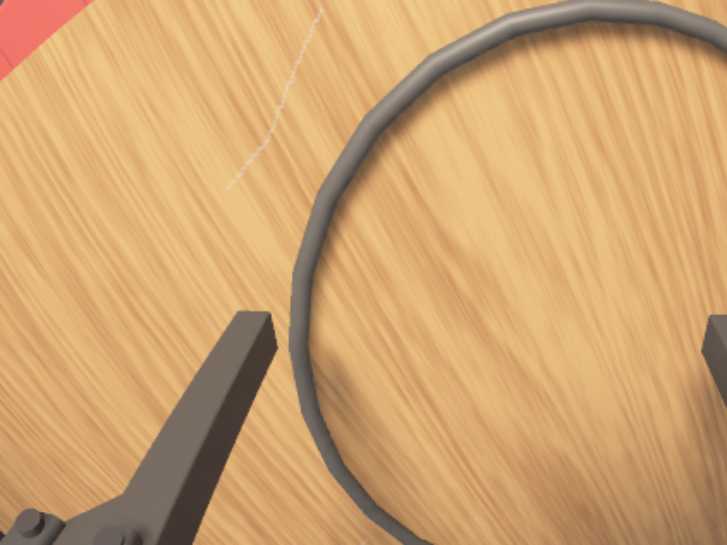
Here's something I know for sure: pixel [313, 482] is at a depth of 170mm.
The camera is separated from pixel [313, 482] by 170mm.
